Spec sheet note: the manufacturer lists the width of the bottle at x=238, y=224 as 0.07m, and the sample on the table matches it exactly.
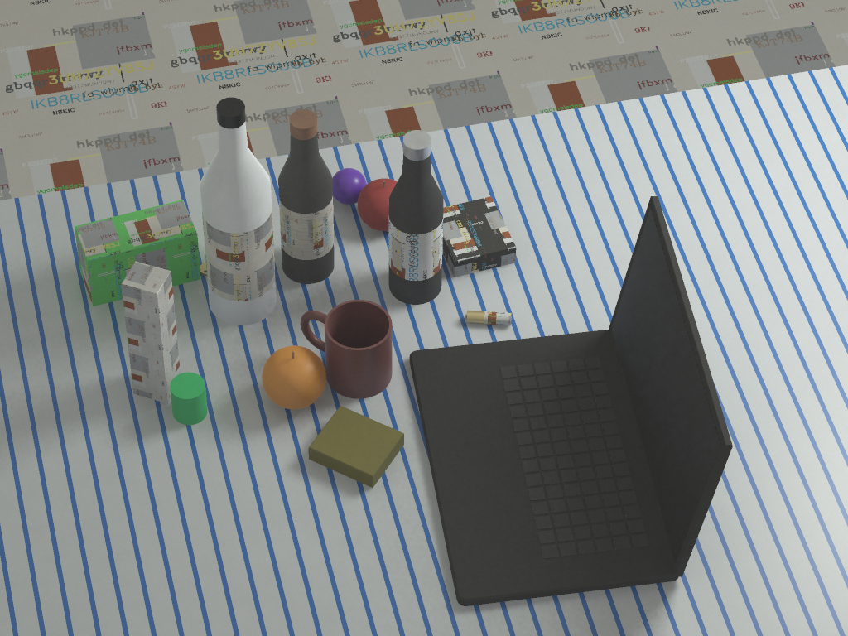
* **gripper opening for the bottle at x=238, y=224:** 0.07m
